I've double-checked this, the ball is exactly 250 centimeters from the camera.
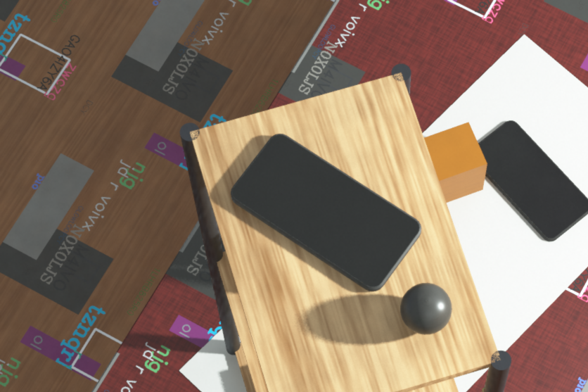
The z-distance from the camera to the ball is 250 centimeters.
